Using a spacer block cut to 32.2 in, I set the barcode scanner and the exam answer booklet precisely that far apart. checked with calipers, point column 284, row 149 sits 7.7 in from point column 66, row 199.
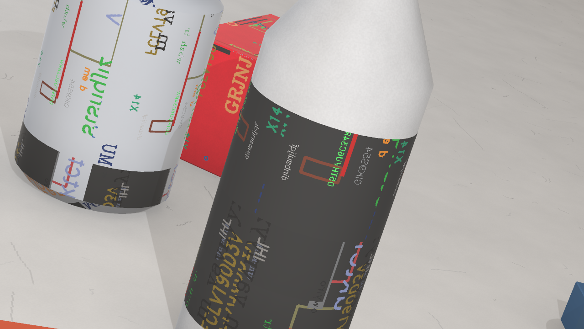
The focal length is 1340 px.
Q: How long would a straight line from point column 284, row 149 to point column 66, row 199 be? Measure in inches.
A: 7.7 in
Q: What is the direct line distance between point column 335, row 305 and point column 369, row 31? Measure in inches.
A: 4.7 in
